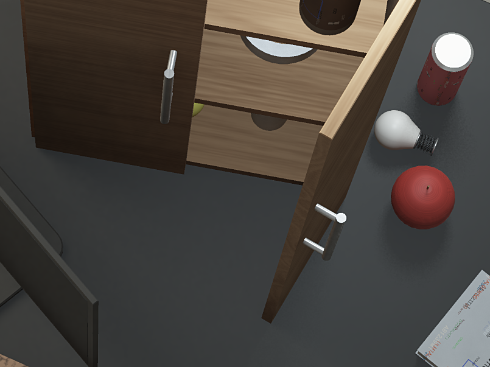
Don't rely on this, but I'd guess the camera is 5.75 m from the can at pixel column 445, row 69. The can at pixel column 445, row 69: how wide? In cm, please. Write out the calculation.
Distance ≈ 263.7 cm
Edges: (426, 60), (463, 77)
Size in the image = √((463 − 426)² + (77 − 60)²) = 41 px
Focal length ≈ 2090 px
Real size = distance × size in the image ÷ focal length = 263.7 × 41 ÷ 2090 = 5.2 cm
